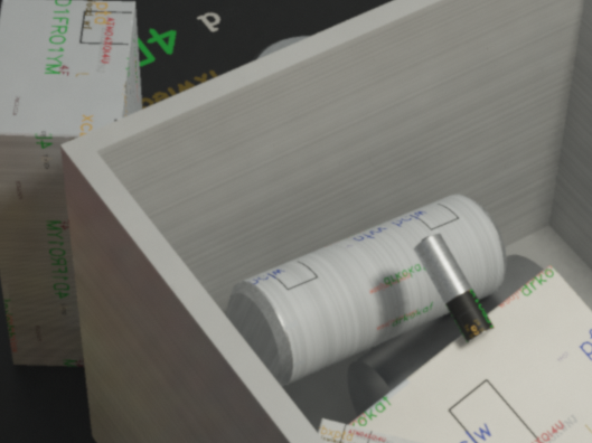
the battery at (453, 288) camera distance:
93.6 centimeters
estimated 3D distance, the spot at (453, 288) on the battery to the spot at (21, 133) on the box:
21.6 centimeters
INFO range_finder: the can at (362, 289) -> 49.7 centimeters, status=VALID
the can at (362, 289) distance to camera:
49.7 centimeters
